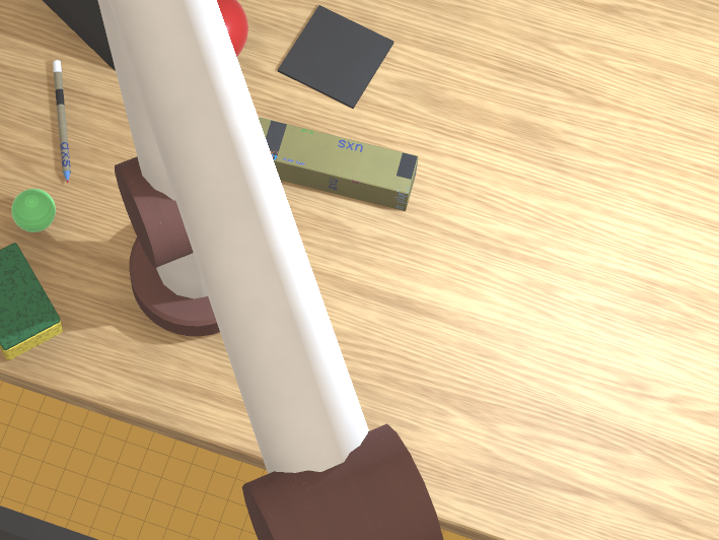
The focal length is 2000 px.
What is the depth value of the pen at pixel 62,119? ~2 m
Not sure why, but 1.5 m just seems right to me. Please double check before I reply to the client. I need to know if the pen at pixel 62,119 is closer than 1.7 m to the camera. No
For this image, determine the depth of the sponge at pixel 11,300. ~1.9 m
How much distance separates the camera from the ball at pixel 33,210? ~1.9 m
